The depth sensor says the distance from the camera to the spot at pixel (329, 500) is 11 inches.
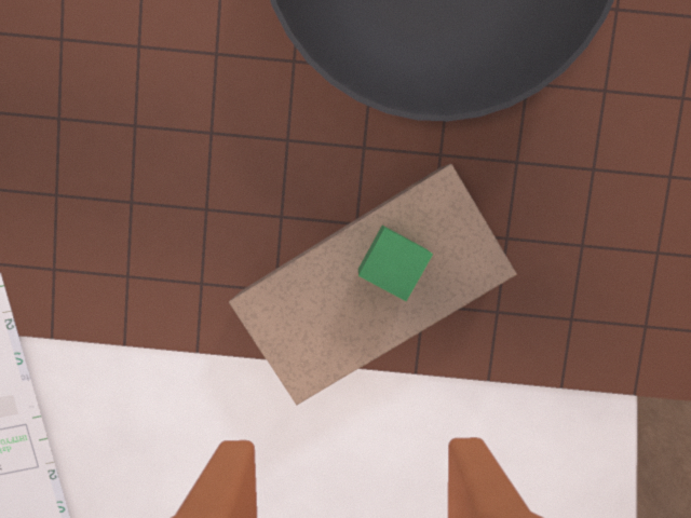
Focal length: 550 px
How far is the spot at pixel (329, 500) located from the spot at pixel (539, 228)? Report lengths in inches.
~6.7 inches.

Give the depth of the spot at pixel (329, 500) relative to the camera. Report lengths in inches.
11 inches.

